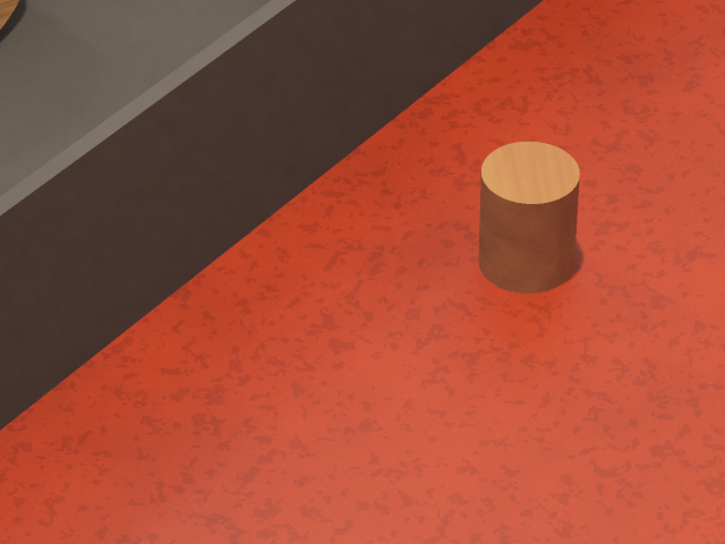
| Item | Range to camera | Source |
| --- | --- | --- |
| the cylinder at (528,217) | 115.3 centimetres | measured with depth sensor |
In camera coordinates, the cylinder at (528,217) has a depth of 115.3 centimetres.
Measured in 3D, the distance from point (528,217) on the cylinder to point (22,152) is 23.2 centimetres.
